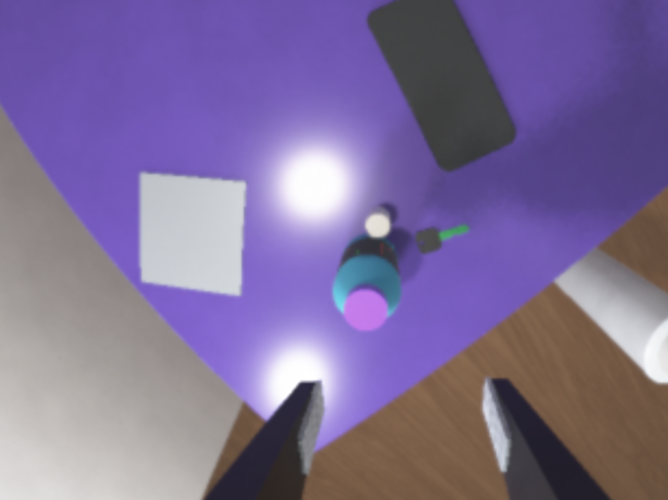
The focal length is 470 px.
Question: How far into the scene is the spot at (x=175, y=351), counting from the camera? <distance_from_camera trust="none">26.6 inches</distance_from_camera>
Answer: 33.9 inches.

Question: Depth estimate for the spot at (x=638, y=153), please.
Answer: 14.6 inches.

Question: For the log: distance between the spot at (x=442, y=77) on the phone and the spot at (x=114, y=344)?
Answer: 26.4 inches.

